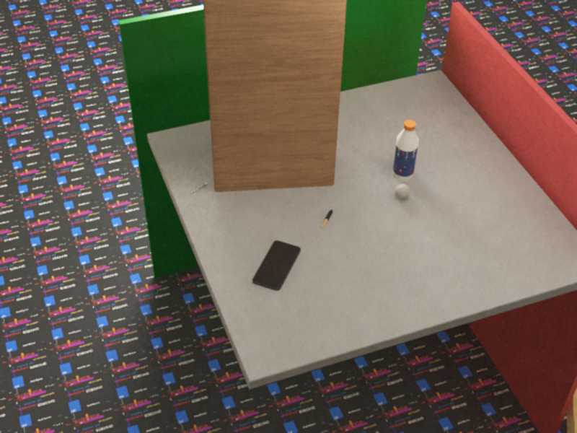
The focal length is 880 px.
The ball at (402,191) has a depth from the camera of 2.3 m.
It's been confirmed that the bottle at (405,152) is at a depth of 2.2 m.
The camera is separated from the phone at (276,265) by 2 m.
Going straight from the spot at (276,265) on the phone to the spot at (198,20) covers 0.8 m.
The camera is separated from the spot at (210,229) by 2.1 m.
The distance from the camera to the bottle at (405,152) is 2.2 m.
